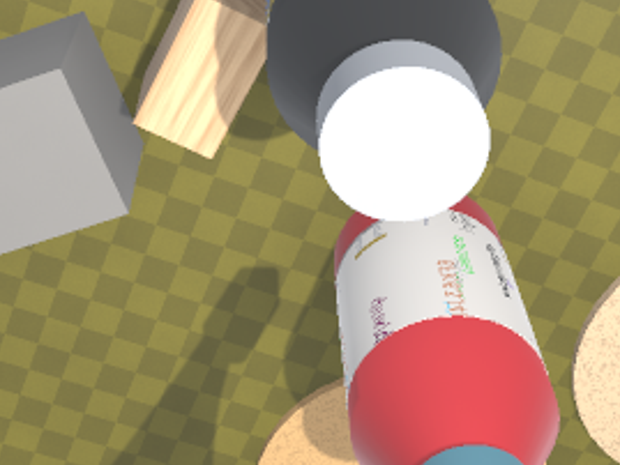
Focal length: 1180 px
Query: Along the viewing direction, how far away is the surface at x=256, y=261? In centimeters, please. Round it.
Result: 37 cm.
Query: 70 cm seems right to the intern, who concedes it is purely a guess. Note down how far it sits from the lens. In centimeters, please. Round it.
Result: 37 cm.
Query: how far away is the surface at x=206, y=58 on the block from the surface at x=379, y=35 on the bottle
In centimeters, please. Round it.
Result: 9 cm.
